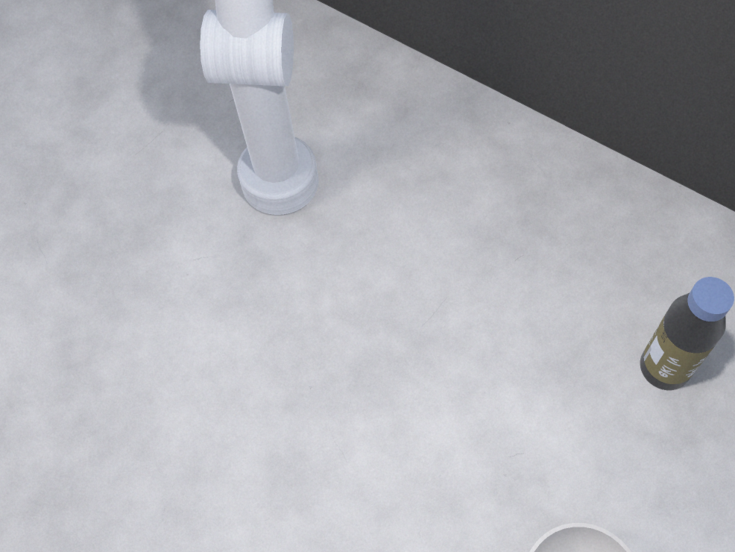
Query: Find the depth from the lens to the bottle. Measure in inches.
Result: 26.1 inches.
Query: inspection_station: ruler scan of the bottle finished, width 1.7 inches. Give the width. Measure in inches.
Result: 1.7 inches.
